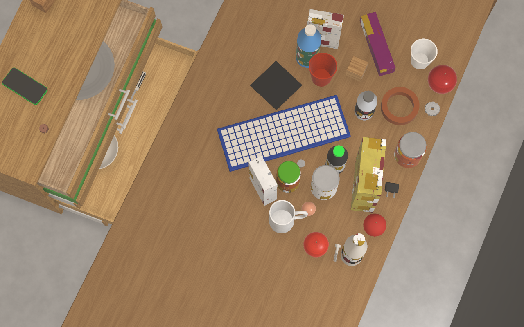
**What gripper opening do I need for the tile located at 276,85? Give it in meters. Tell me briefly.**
Measured across, the tile located at 276,85 comes to 0.1 metres.

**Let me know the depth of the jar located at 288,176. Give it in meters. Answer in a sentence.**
The camera depth at the jar located at 288,176 is 2.63 metres.

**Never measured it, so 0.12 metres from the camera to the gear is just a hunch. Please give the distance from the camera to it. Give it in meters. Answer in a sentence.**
Relative to the camera, the gear sits at a depth of 2.8 metres.

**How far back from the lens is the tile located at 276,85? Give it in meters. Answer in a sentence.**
Along the camera's viewing axis, the tile located at 276,85 is 2.82 metres out.

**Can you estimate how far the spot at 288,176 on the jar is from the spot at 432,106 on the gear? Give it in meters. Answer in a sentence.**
The segment joining the spot at 432,106 on the gear and the spot at 288,176 on the jar has a length of 0.49 metres.

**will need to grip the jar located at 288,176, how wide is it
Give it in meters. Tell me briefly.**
Measured across, the jar located at 288,176 comes to 0.06 metres.

